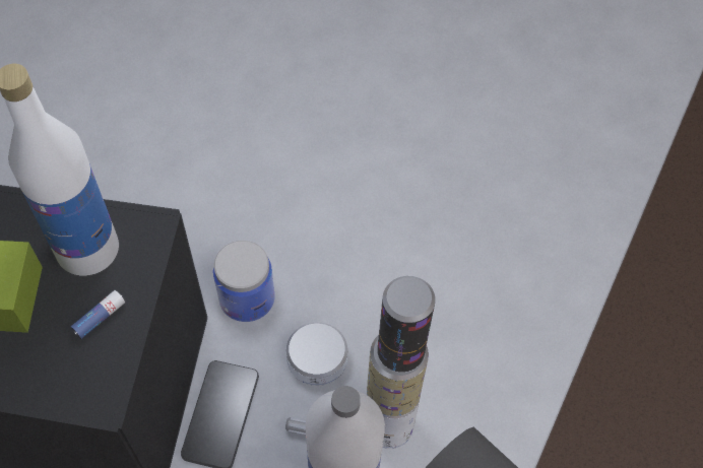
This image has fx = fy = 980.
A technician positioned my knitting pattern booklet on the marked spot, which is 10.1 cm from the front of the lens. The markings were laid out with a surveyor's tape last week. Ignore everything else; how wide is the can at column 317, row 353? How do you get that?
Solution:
Distance from the camera ≈ 134.1 cm
Endpoints: (286, 353), (346, 353)
Apparent span = 346 - 286 = 60 px
Physical span = distance from the camera * apparent span / focal length = 134.1 * 60 / 980 = 8.2 cm
